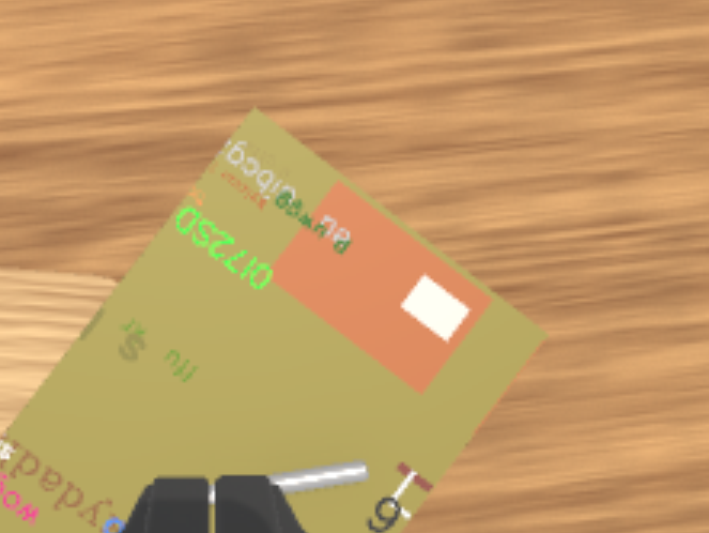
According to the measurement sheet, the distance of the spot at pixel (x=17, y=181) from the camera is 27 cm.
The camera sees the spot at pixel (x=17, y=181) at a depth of 27 cm.
